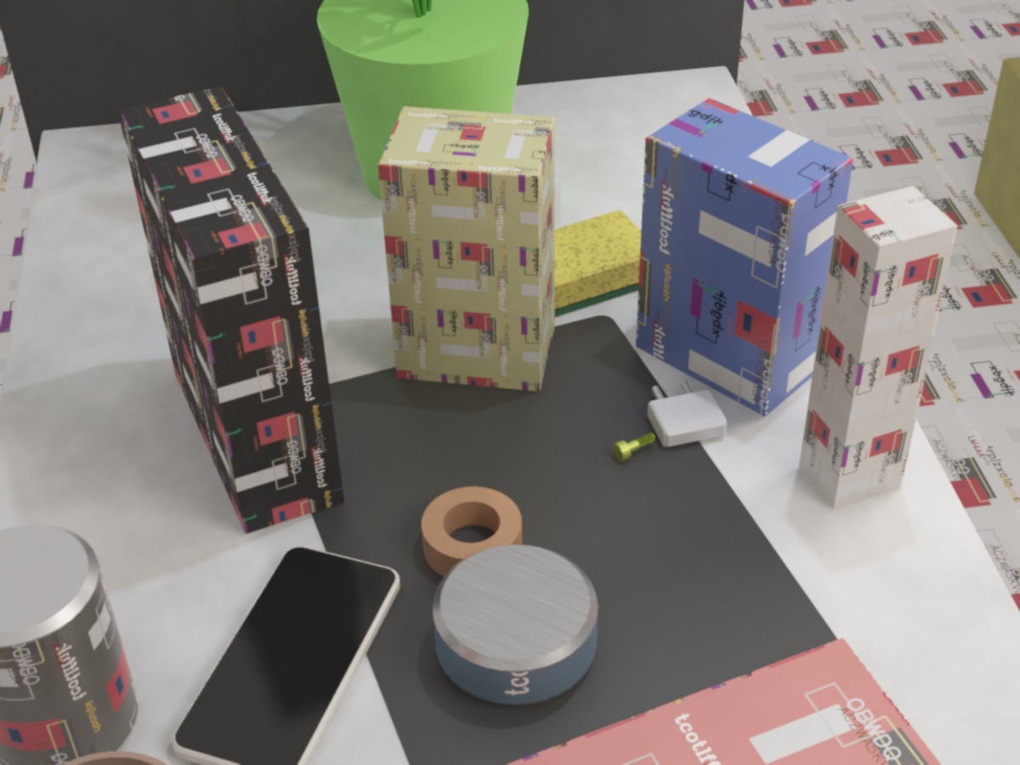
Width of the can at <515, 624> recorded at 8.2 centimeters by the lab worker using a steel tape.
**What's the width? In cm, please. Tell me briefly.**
The width across the can at <515, 624> works out to 8.2 centimeters.

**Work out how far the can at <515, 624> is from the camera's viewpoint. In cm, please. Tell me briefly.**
Relative to the camera, the can at <515, 624> sits at a depth of 74.9 centimeters.

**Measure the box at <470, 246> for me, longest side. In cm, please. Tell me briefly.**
The overall length of the box at <470, 246> works out to 17 centimeters.

